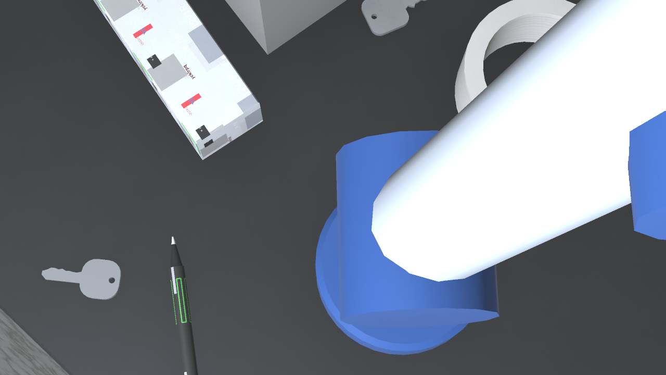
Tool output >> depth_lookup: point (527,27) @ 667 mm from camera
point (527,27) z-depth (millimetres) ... 667
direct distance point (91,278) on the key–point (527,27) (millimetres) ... 329
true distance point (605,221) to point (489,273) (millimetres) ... 184
